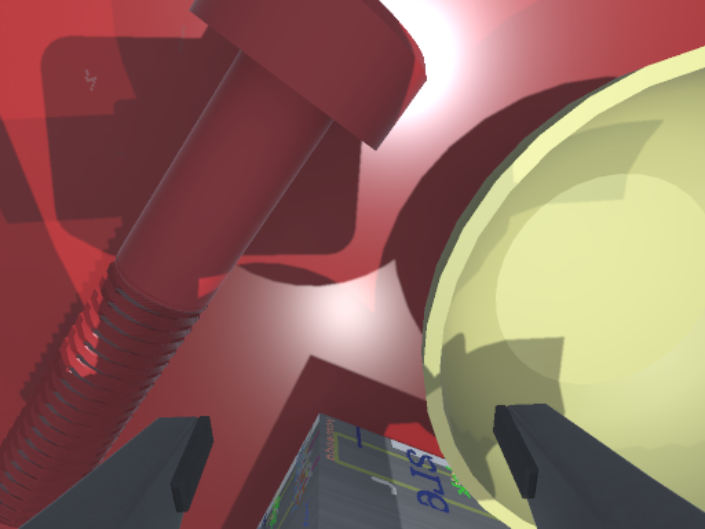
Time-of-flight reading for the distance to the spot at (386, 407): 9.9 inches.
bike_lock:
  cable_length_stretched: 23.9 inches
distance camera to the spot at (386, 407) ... 9.9 inches
